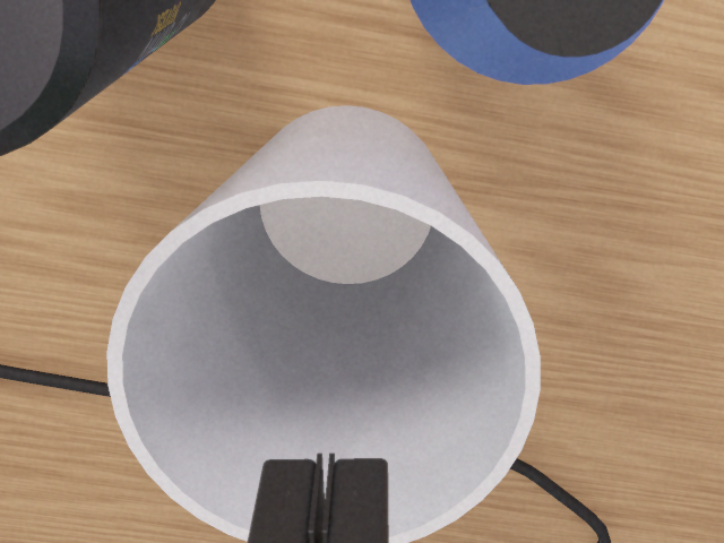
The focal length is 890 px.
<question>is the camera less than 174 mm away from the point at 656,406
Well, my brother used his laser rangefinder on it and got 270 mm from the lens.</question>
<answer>no</answer>
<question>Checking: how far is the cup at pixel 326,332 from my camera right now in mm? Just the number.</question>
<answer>231</answer>
